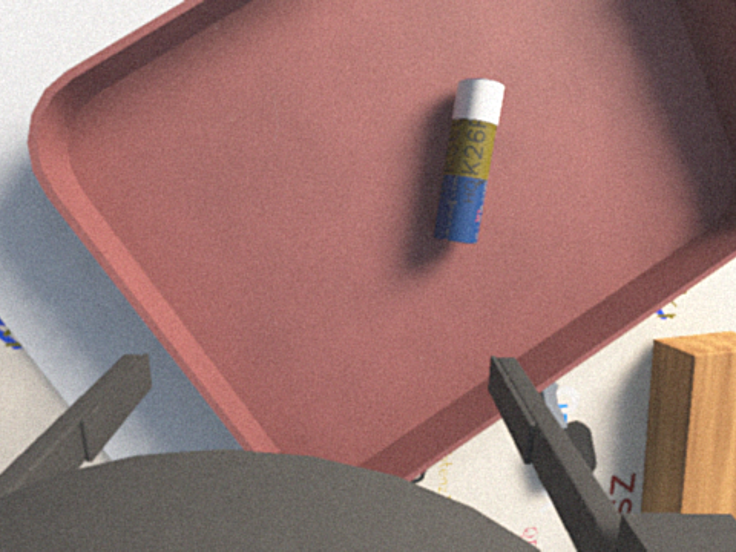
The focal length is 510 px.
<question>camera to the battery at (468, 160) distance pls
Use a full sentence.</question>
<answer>Relative to the camera, the battery at (468, 160) sits at a depth of 15.9 cm.</answer>
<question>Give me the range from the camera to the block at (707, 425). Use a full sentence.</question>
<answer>The camera sees the block at (707, 425) at a depth of 19.4 cm.</answer>
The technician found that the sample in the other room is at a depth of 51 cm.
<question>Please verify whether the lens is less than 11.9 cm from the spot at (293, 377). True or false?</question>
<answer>false</answer>
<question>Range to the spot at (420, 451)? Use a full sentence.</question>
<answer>The spot at (420, 451) has a depth from the camera of 17.3 cm.</answer>
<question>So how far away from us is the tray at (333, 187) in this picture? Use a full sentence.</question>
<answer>Seen from the camera, the tray at (333, 187) lies at a depth of 16.5 cm.</answer>
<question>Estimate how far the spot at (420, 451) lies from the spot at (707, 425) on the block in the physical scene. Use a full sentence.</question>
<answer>A straight line from the spot at (707, 425) on the block to the spot at (420, 451) would be 11.1 cm long.</answer>
